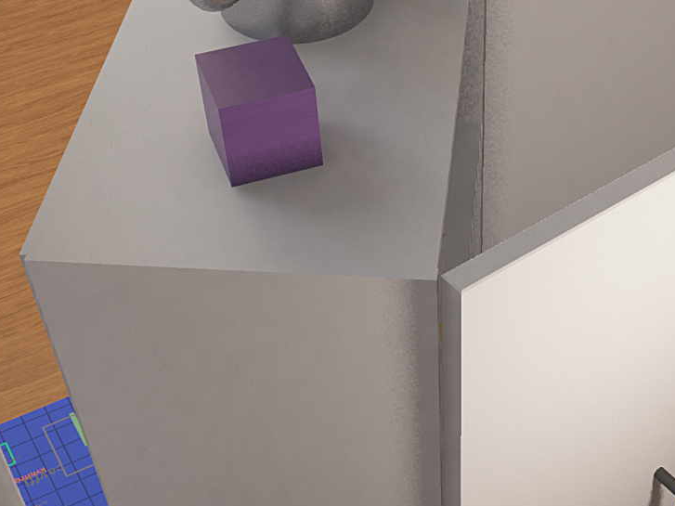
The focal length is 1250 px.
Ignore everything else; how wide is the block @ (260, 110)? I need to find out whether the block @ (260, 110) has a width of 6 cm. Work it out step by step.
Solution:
Distance from the camera ≈ 54.7 cm
Opposite edges: (207, 122), (315, 99)
Size in the image = √((315 - 207)² + (122 - 99)²) = 110 px
Physical size = distance from the camera · size in the image / focal length = 54.7 · 110 / 1250 = 4.8 cm
